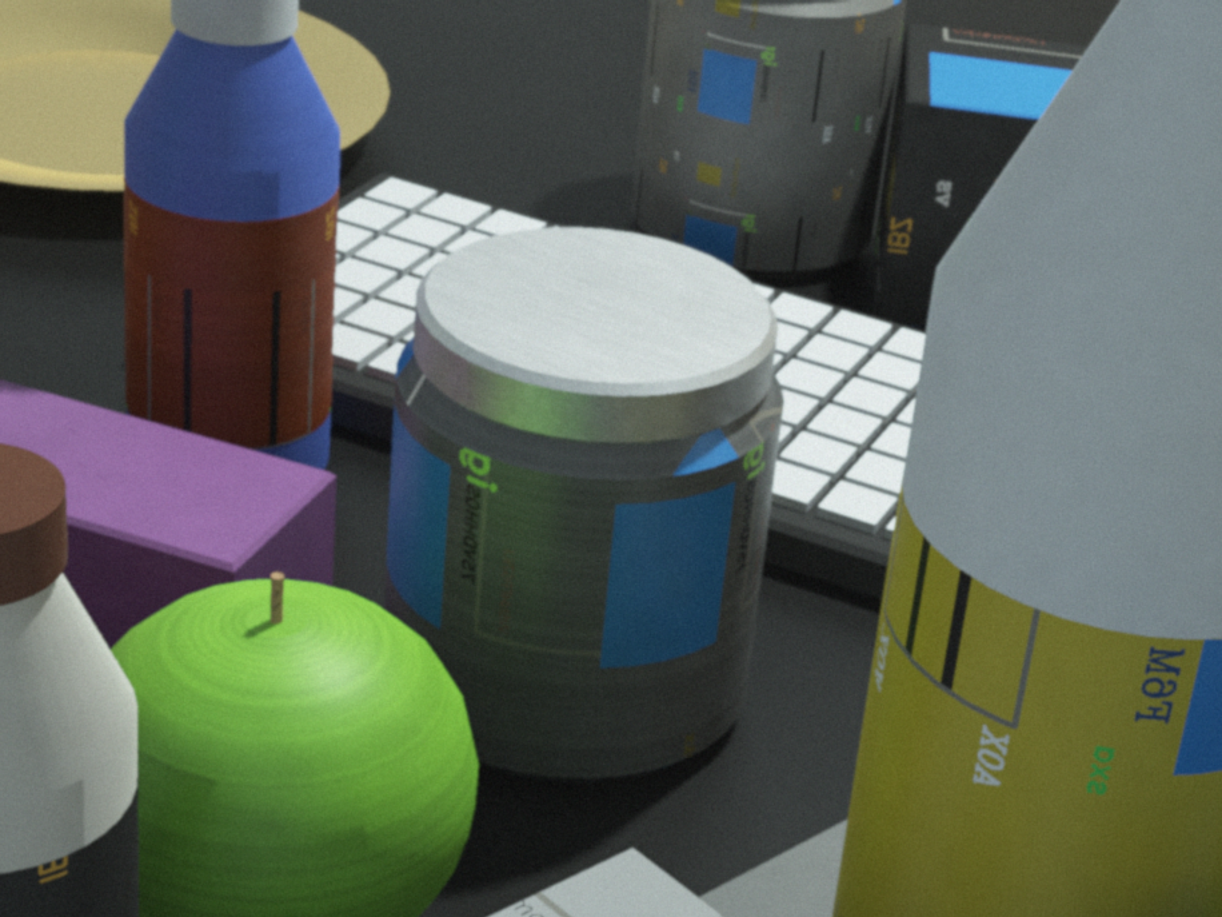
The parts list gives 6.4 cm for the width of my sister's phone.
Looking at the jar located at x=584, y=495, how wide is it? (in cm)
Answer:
roughly 8.3 cm
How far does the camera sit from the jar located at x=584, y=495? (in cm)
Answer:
About 56.8 cm.
